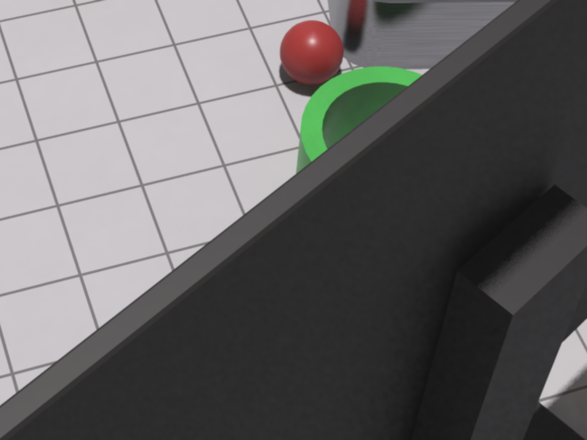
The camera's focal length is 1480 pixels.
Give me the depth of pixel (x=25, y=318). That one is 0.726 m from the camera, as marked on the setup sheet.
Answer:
0.726 m.
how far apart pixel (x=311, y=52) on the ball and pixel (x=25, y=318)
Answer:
Approximately 0.212 m.
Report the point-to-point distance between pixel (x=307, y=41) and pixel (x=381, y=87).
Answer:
Approximately 0.052 m.
